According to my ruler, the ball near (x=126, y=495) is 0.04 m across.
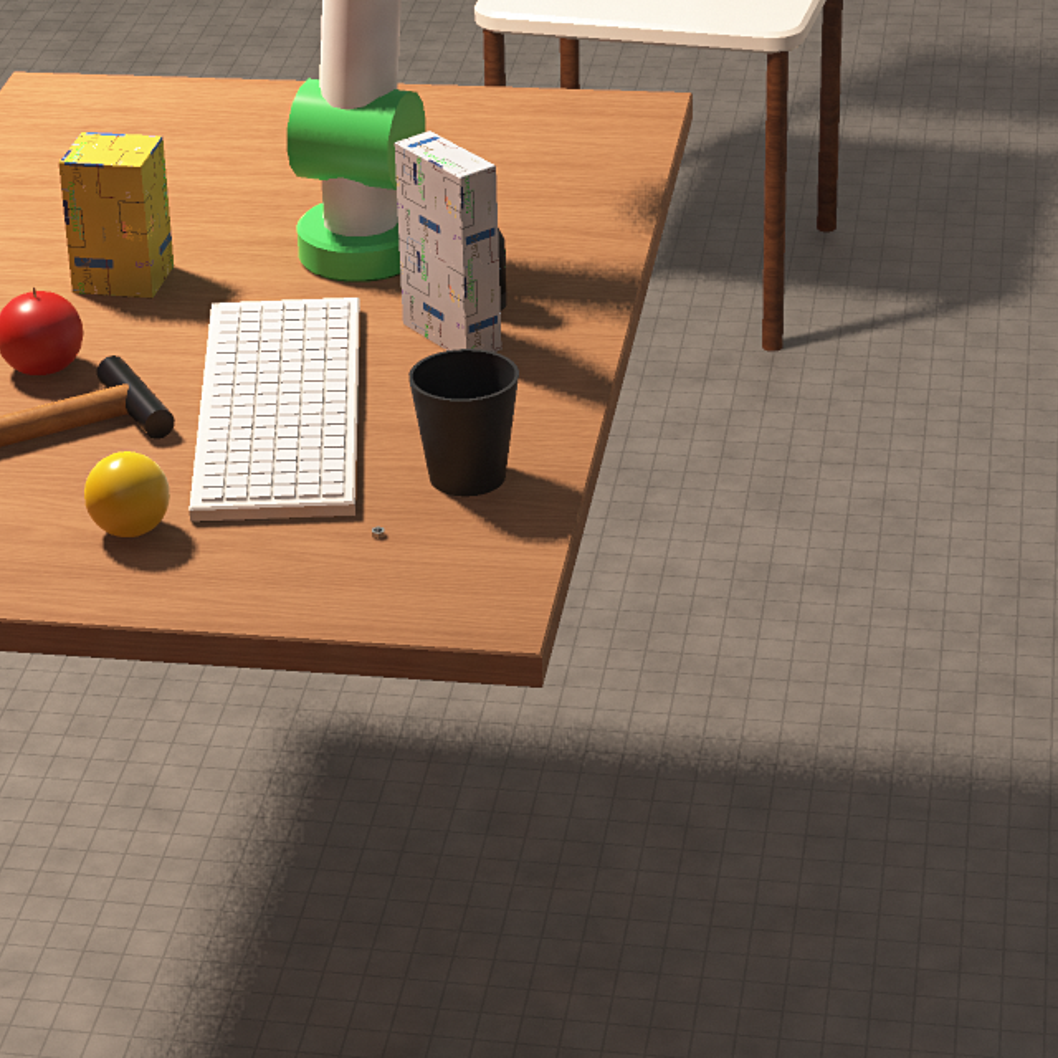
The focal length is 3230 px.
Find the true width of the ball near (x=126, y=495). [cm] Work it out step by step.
Actual size ≈ 4.0 cm (from the question)
So the width is 4.0 cm.
